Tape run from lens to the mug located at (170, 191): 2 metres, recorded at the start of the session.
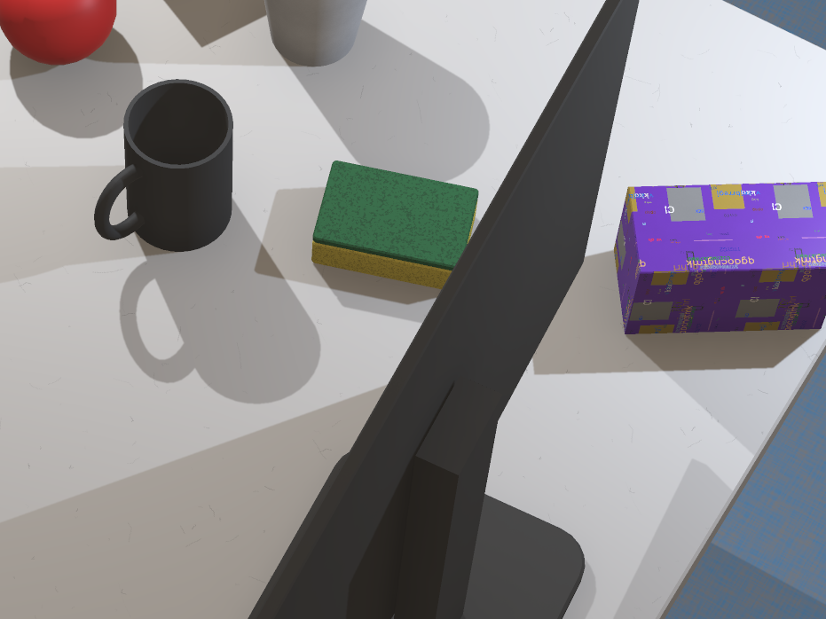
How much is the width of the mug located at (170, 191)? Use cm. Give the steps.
Depth = 200.0 cm (from the question)
Edge pixels: (125, 155), (232, 175)
Size in the image = √((232 − 125)² + (175 − 155)²) = 109 px
Focal length ≈ 2790 px
Physical size = depth × size in the image ÷ focal length = 200.0 × 109 ÷ 2790 = 7.8 cm
